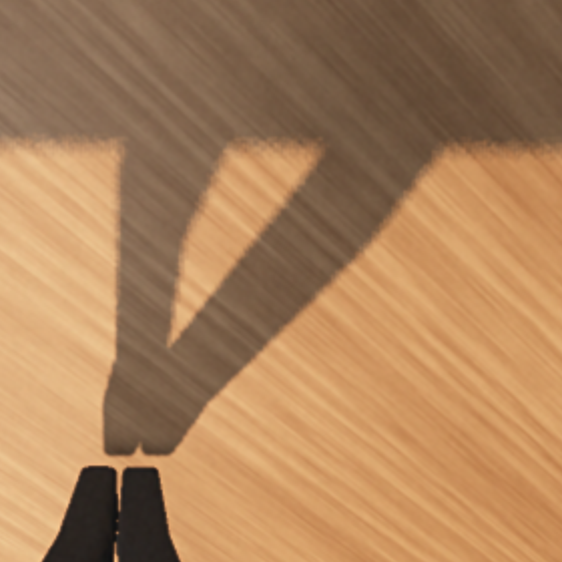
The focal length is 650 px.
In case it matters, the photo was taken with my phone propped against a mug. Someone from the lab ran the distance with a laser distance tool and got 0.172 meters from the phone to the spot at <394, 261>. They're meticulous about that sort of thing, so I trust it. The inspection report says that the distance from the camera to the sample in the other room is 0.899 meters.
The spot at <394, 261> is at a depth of 0.172 meters.
